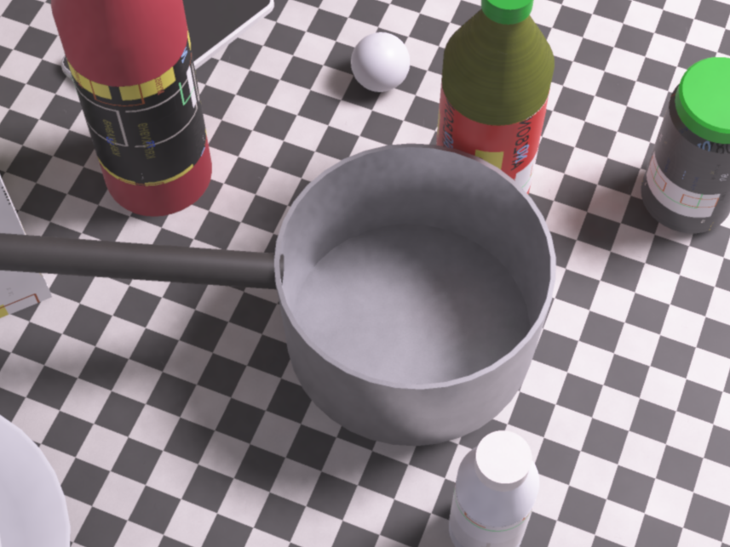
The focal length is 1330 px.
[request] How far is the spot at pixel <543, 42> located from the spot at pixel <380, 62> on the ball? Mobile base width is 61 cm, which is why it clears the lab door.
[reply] 18.1 cm
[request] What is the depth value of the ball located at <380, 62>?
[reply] 94.2 cm
